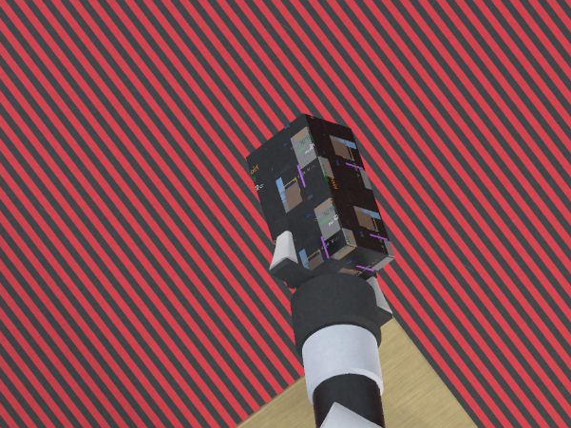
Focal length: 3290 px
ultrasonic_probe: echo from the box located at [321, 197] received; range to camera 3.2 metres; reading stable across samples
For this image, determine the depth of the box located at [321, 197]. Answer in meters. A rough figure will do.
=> 3.2 metres.
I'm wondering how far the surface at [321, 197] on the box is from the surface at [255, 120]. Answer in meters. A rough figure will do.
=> 1.1 metres.
